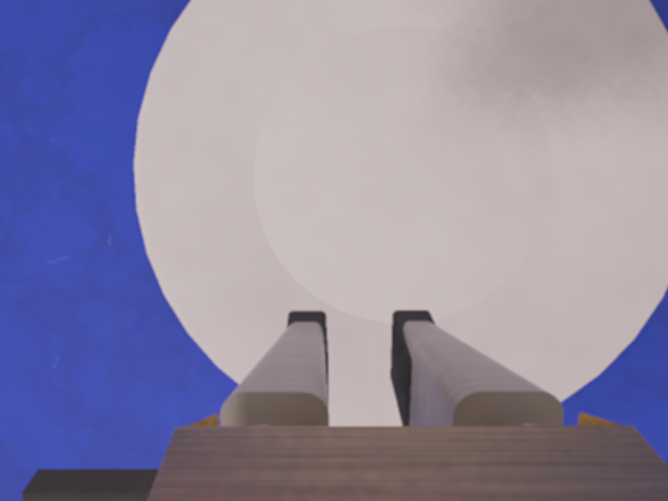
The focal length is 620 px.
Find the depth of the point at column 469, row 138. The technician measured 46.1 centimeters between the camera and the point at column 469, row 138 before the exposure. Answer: 46.1 centimeters
